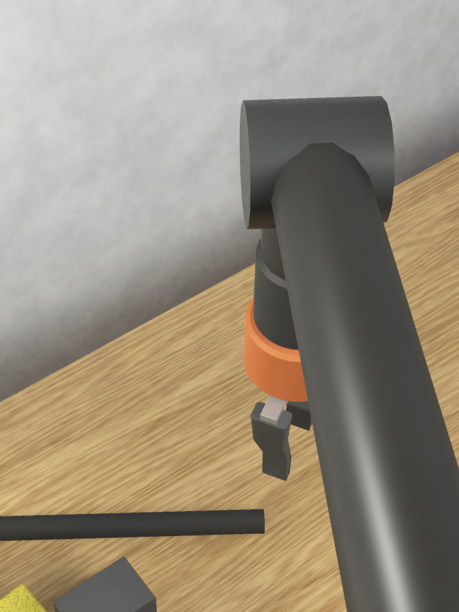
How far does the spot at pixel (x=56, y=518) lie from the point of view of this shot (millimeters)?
1192
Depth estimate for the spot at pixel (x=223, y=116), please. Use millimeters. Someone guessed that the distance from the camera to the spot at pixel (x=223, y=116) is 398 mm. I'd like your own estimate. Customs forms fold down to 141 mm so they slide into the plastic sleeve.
1573
